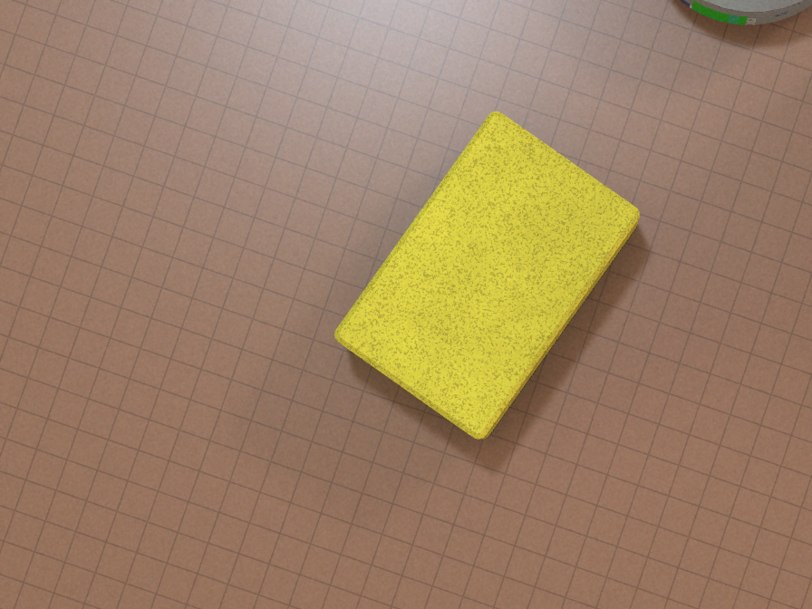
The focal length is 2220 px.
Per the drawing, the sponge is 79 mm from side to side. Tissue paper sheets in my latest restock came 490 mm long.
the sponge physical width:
79 mm
